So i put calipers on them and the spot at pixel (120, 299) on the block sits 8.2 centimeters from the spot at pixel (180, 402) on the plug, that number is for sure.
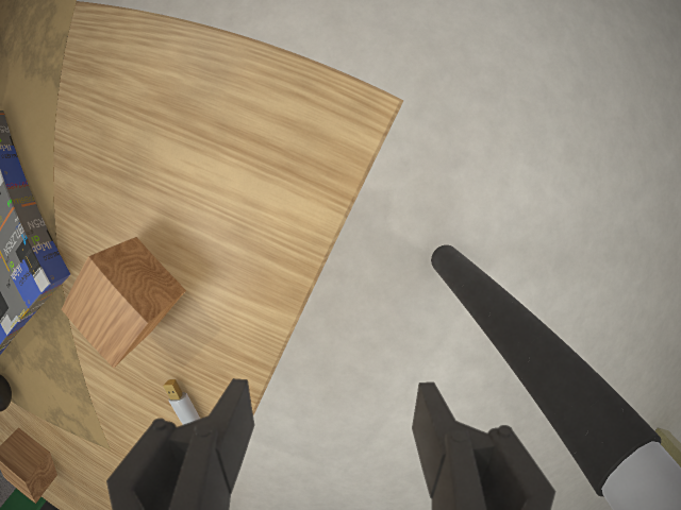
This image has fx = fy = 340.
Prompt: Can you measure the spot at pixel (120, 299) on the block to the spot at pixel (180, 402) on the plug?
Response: 8.2 centimeters.

